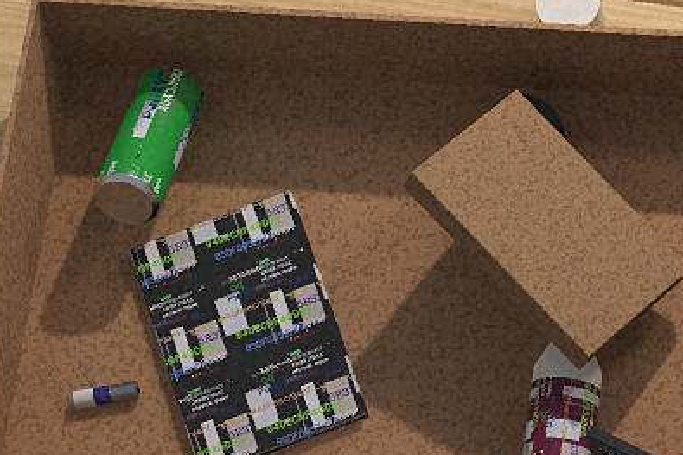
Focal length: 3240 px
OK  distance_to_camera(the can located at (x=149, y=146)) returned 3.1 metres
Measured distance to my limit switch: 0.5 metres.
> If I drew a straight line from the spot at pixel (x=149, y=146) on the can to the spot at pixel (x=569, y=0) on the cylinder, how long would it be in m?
roughly 0.43 metres
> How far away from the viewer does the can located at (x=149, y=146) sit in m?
3.1 metres
